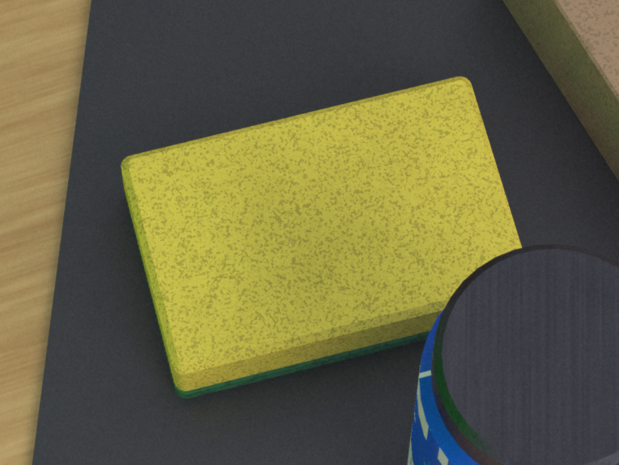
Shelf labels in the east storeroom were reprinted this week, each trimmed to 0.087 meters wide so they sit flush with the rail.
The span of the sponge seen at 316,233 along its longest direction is 0.101 meters.
